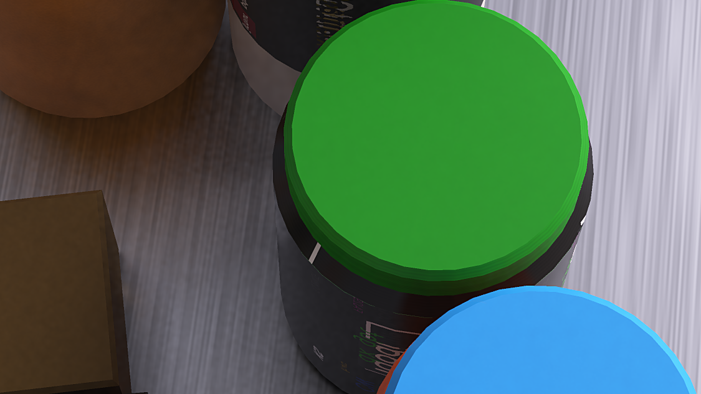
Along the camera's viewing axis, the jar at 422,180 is 19.7 inches out.
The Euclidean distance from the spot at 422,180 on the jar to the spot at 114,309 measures 4.2 inches.
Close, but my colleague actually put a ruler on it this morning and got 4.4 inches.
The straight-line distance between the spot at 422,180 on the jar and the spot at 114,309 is 4.4 inches.
